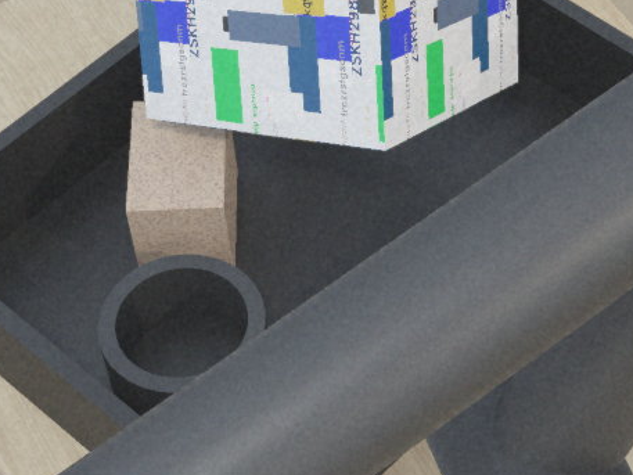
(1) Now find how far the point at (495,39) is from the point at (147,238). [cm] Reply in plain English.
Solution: The vector from the point at (147,238) to the point at (495,39) has a length of 23.7 centimeters.
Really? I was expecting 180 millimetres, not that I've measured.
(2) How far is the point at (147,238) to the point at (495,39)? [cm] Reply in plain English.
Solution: The vector from the point at (147,238) to the point at (495,39) has a length of 23.7 centimeters.
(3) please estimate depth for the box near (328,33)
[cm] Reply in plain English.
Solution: The depth at the box near (328,33) is 97.9 centimeters.
